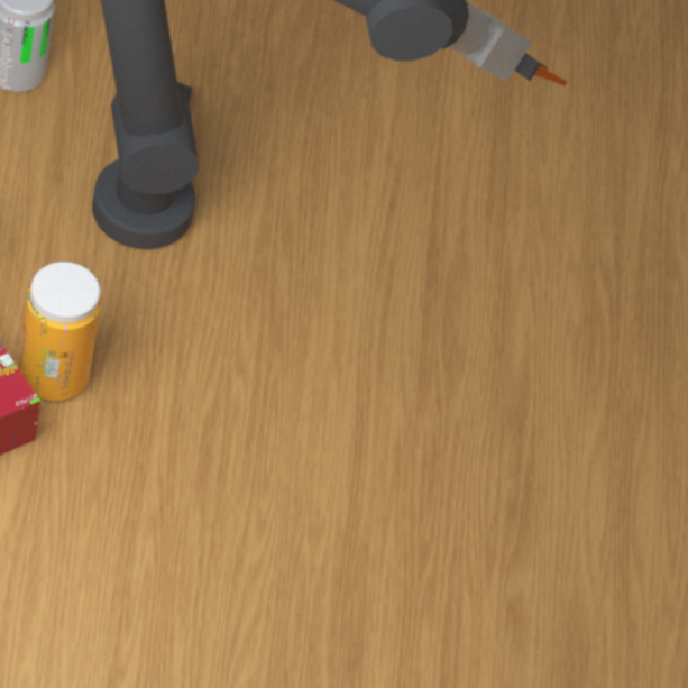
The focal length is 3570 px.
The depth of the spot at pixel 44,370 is 3.68 m.
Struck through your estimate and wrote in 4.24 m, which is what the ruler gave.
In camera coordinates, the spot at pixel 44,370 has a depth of 4.24 m.
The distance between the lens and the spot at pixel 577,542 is 4.28 m.
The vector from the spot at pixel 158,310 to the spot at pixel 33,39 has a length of 0.39 m.
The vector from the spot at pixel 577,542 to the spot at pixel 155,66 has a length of 0.76 m.
